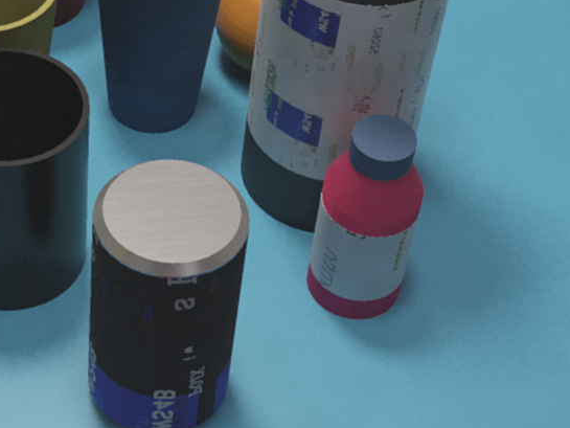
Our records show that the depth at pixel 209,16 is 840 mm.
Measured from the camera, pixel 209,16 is 840 mm away.
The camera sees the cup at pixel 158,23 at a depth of 824 mm.
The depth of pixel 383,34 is 756 mm.
